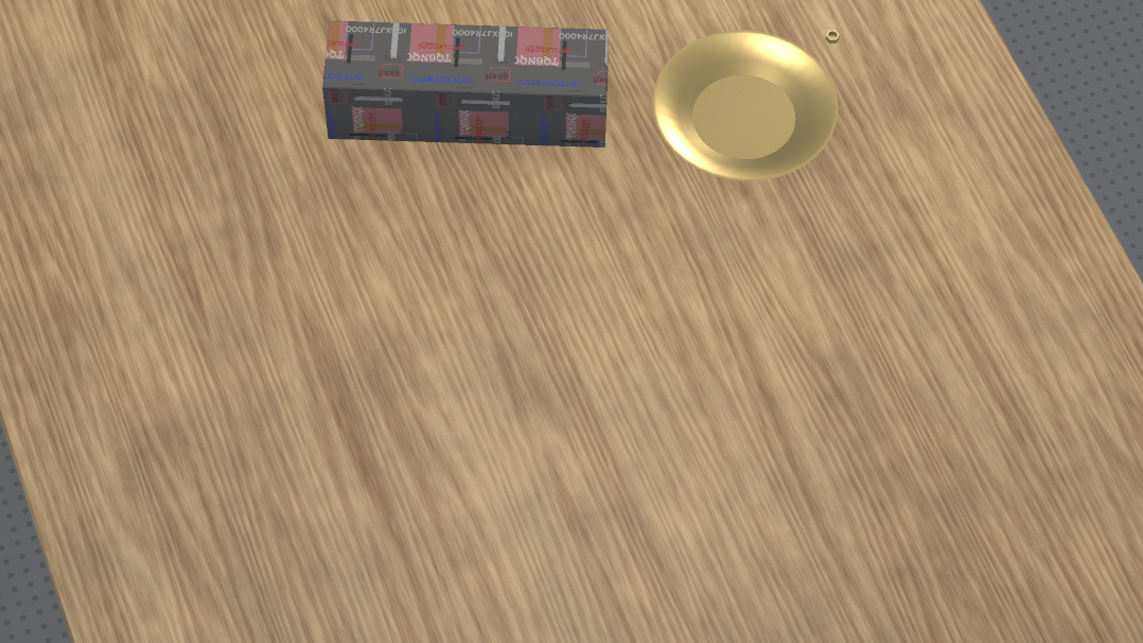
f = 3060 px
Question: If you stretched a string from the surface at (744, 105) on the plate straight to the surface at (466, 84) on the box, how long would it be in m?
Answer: Approx. 0.22 m.

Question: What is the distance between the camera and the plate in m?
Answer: Approx. 2.37 m.

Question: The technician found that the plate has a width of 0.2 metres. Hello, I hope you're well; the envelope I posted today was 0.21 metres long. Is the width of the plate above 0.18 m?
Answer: Yep.

